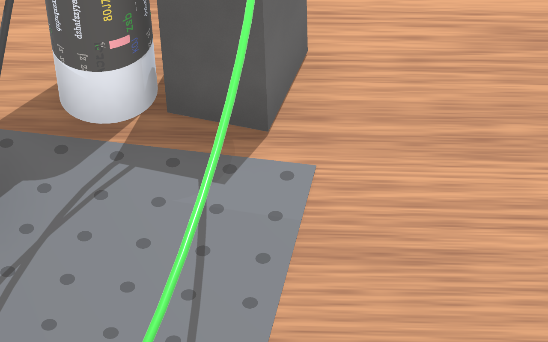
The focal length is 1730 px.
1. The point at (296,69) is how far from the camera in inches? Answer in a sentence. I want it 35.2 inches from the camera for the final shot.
The camera is 41.6 inches from the point at (296,69).
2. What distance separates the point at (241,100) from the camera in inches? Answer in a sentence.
I'd say 39.7 inches.
